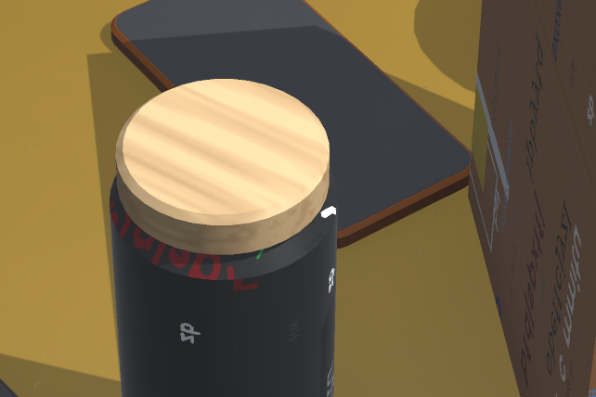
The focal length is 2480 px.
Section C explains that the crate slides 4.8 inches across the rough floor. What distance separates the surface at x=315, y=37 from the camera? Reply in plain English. The surface at x=315, y=37 sits about 35.9 inches away.
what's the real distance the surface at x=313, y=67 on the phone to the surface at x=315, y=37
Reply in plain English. Around 0.7 inches.
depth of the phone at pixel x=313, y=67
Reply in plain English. I'd estimate 35.4 inches.
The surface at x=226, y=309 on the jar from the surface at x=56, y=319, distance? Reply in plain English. approx 6.5 inches
